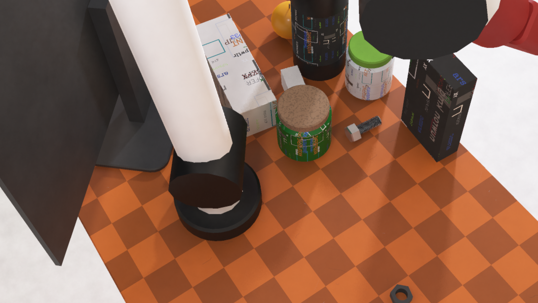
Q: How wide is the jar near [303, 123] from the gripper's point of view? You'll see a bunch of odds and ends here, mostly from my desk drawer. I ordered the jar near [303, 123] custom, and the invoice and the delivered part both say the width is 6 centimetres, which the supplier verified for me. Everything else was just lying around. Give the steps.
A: True size = 6.0 cm (as stated)
So the width is 6.0 cm.
